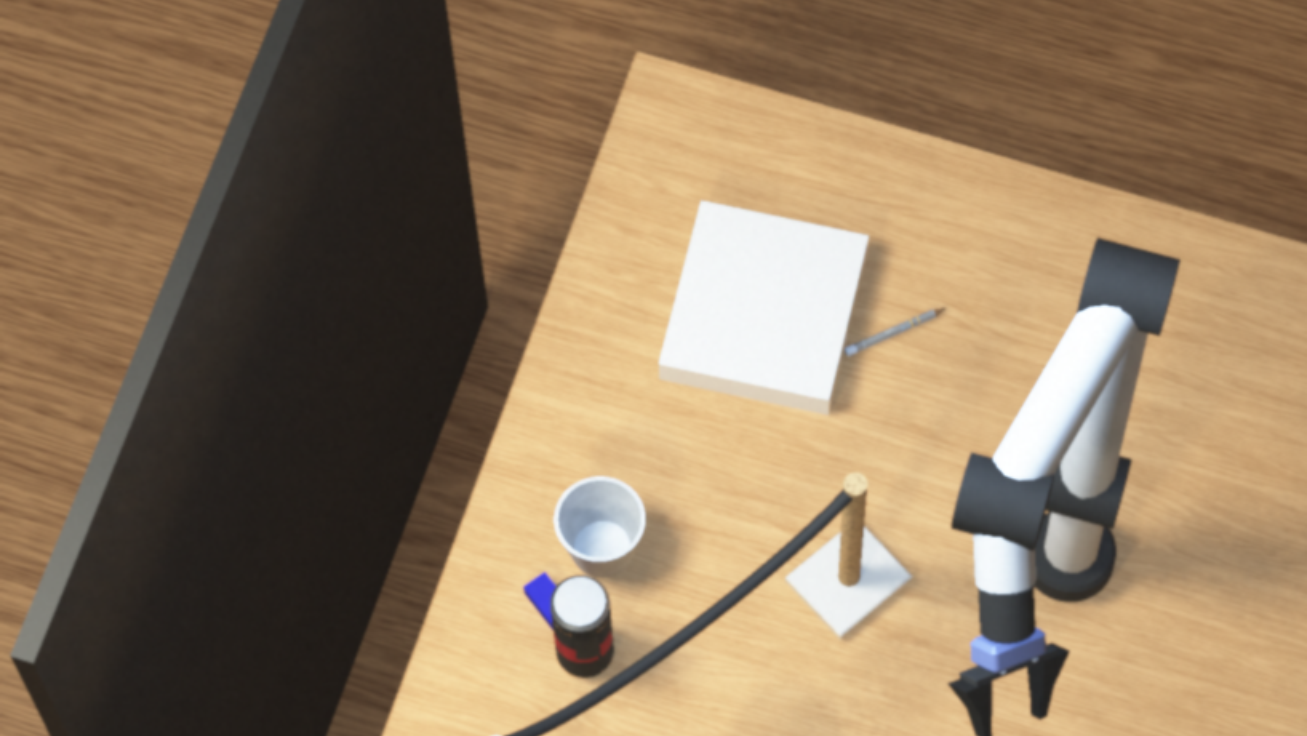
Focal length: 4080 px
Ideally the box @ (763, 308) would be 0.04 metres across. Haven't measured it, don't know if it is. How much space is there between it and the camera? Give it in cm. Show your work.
True size ≈ 16.4 cm
Edges: (678, 287), (848, 327)
Size in pixels = √((848 - 678)² + (327 - 287)²) = 175 px
Depth = focal length · true size / size in pixels = 4080 · 16.4 / 175 = 382.4 cm
